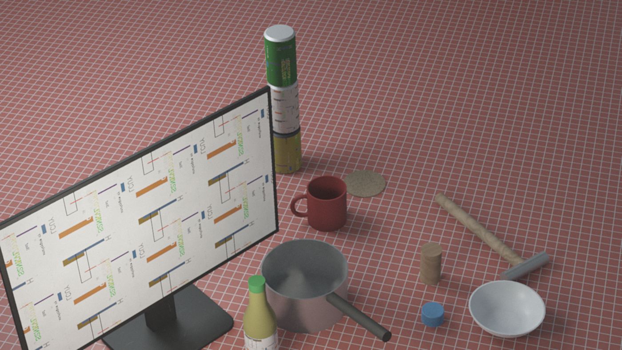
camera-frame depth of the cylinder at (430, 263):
2.19 meters
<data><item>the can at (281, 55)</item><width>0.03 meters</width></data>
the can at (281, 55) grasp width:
0.03 meters
